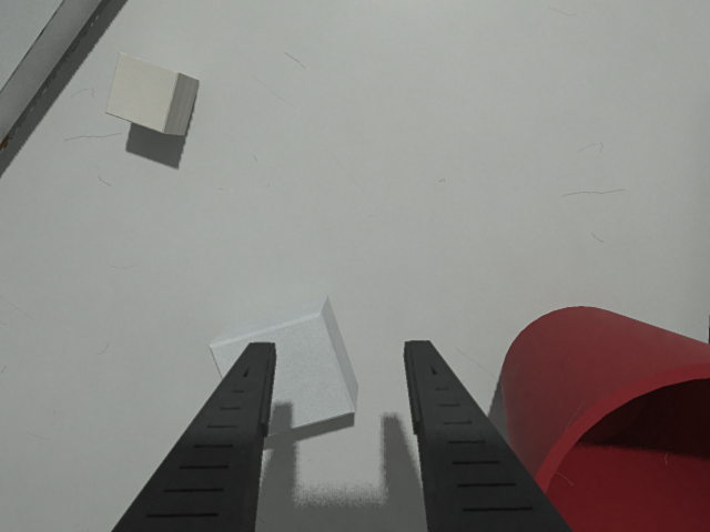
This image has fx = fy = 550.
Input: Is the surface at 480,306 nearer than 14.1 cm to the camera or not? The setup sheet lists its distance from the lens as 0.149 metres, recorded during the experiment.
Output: No.
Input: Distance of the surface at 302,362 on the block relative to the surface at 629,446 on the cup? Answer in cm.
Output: About 8.9 cm.
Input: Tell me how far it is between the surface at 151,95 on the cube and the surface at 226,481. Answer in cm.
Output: About 9.5 cm.
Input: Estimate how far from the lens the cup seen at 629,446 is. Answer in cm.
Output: About 14.5 cm.
